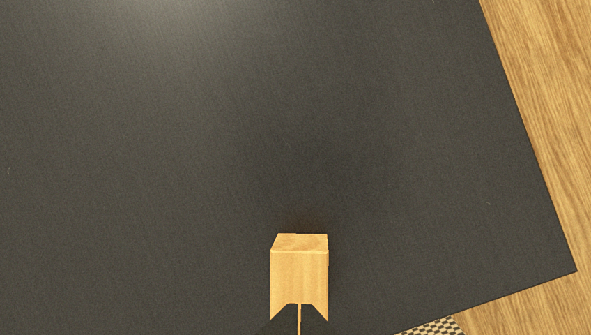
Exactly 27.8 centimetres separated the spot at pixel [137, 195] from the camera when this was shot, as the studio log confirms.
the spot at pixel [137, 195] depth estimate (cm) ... 27.8
